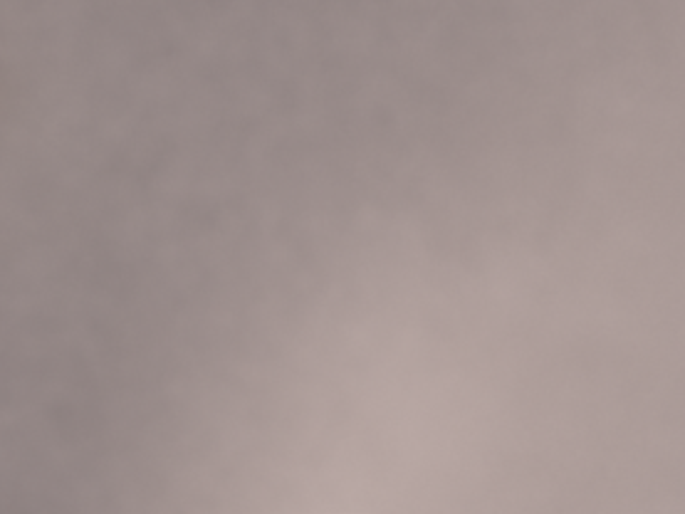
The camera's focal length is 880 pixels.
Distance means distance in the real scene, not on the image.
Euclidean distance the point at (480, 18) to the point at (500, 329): 0.076 metres
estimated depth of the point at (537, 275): 0.223 metres
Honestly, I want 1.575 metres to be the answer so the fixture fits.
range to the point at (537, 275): 0.223 metres
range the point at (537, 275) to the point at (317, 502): 0.094 metres
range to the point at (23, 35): 0.225 metres
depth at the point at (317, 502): 0.257 metres
